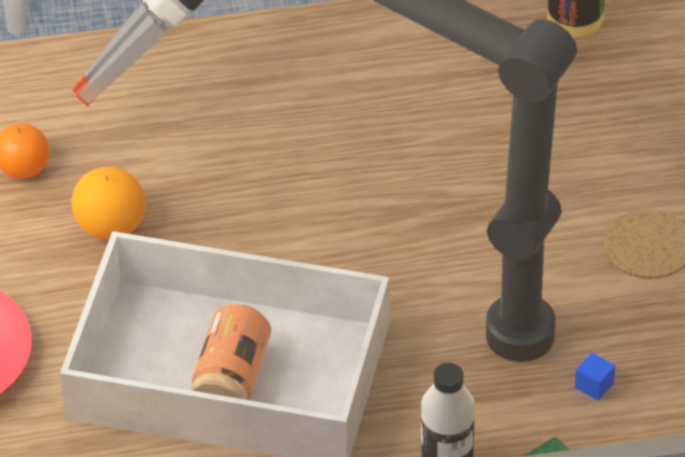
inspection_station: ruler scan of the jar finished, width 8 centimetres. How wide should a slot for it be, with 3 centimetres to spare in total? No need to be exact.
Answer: 11 centimetres
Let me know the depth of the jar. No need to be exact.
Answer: approx. 470 centimetres
